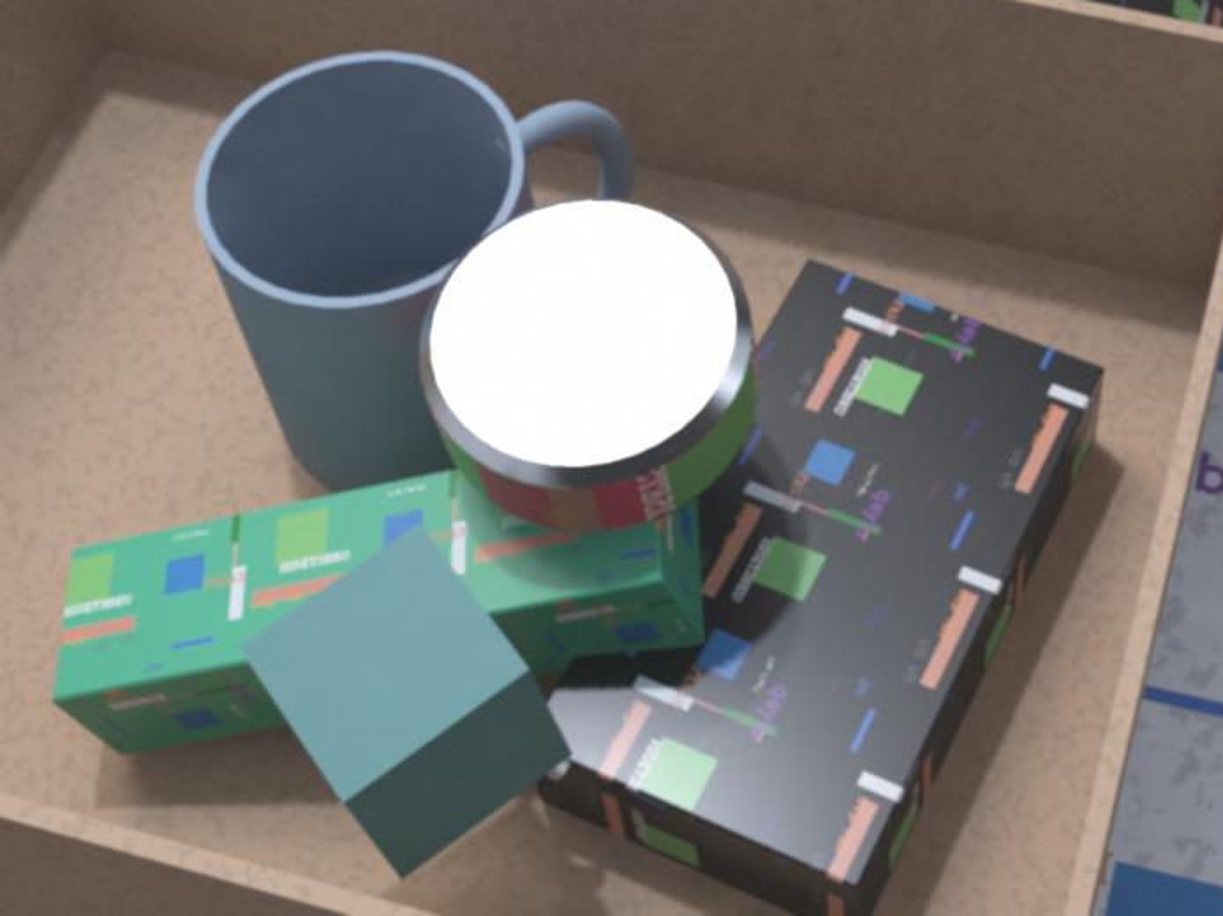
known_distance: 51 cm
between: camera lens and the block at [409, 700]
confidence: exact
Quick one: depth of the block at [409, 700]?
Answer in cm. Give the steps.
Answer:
Depth = 51.0 cm (as stated)
Answer: 51.0 cm
